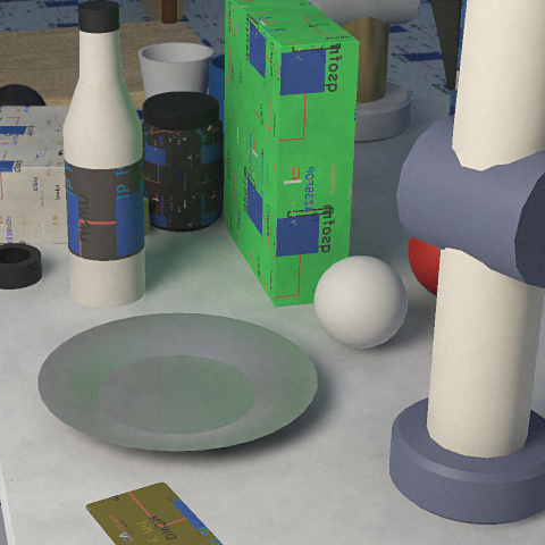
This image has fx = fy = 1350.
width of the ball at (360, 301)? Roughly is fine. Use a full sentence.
The true width of the ball at (360, 301) is 6 centimeters.
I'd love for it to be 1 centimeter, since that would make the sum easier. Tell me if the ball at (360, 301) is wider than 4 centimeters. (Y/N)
Y
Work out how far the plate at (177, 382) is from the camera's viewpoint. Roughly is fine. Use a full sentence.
The plate at (177, 382) sits 94 centimeters from the camera.
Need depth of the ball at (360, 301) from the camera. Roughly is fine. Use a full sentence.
Along the camera's viewing axis, the ball at (360, 301) is 94 centimeters out.
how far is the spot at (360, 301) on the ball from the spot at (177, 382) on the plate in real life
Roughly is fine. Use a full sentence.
The straight-line distance between the spot at (177, 382) on the plate and the spot at (360, 301) on the ball is 14 centimeters.
